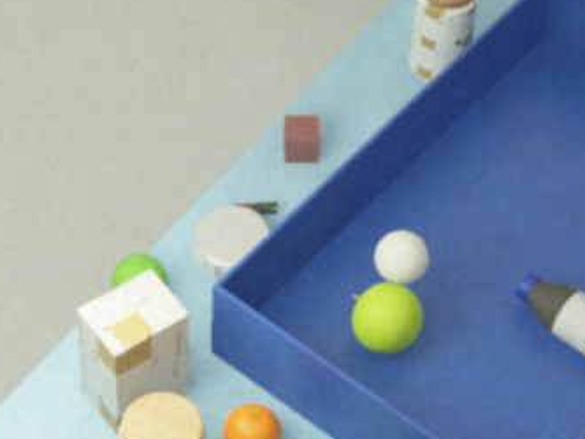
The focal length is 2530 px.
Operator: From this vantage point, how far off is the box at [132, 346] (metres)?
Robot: 2.53 m
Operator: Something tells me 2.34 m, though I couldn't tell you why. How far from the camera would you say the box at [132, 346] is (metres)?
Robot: 2.53 m
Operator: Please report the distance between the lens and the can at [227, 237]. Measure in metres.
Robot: 2.76 m
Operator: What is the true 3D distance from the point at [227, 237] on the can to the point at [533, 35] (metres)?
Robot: 0.47 m
